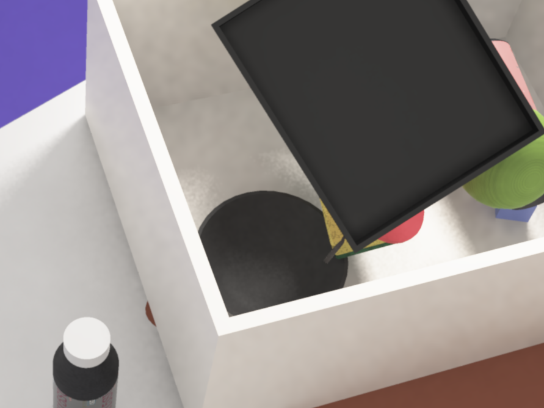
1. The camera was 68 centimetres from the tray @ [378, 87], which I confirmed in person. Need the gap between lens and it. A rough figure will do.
68 centimetres
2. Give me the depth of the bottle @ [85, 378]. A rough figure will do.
About 64 centimetres
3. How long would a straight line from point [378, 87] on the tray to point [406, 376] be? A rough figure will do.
About 17 centimetres
